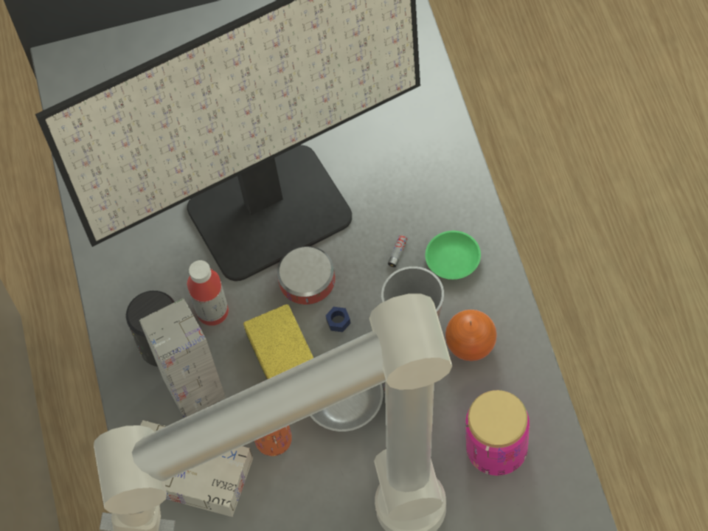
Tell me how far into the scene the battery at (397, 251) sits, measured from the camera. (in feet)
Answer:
8.1
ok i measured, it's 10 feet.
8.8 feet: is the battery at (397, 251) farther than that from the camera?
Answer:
yes
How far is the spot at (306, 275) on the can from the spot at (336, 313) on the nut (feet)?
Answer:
0.3
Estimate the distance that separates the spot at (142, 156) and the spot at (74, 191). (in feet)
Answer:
0.4
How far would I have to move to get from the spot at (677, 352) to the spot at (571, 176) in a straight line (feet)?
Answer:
1.9
